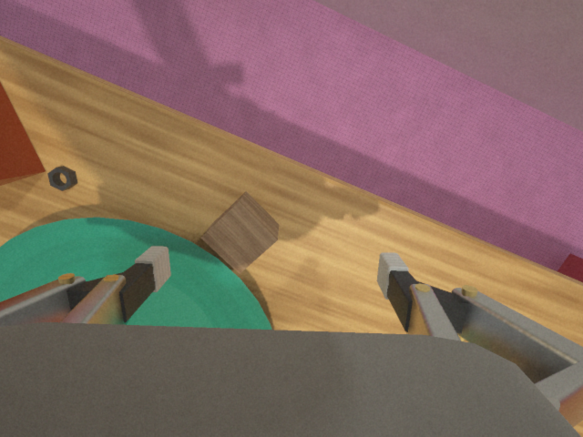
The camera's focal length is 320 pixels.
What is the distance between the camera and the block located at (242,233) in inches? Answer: 6.9
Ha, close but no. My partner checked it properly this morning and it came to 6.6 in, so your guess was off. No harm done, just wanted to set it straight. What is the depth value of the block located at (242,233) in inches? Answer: 6.6
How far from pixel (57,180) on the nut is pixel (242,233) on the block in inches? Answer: 4.6
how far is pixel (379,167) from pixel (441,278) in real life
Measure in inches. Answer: 29.4
